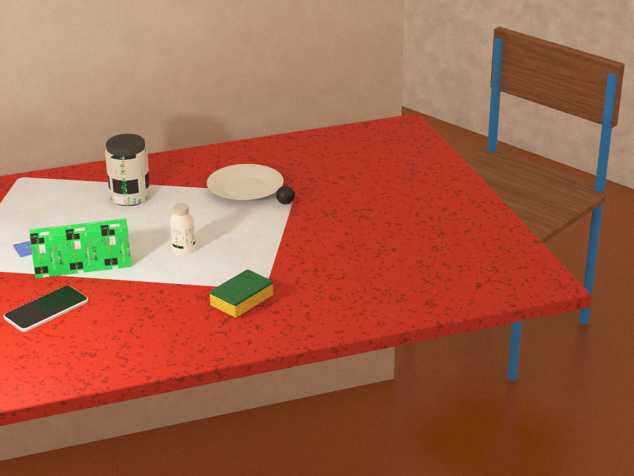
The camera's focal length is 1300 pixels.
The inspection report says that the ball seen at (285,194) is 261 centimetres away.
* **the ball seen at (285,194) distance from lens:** 261 centimetres
